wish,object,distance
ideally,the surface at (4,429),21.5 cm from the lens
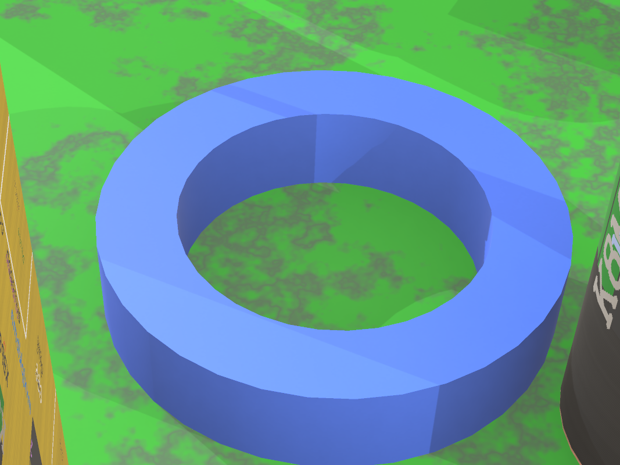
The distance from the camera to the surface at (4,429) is 17.1 cm.
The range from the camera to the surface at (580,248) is 33.4 cm.
